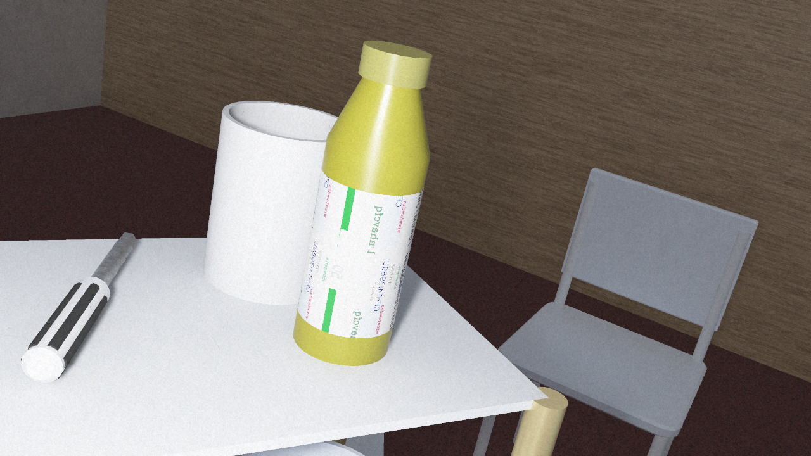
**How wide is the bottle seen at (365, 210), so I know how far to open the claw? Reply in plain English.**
Looks like 4.6 centimetres.

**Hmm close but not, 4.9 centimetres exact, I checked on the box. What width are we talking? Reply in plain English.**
4.9 centimetres wide.

